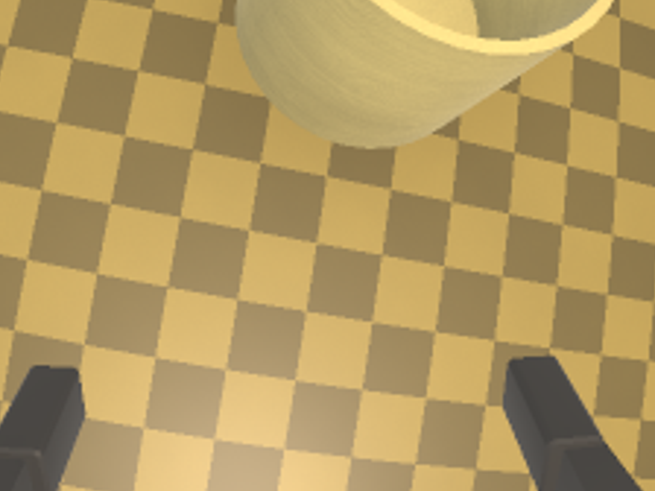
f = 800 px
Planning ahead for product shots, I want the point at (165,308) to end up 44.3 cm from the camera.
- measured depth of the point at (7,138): 20.7 cm.
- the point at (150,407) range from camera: 20.9 cm.
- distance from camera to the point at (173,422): 21.1 cm.
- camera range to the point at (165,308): 21.3 cm.
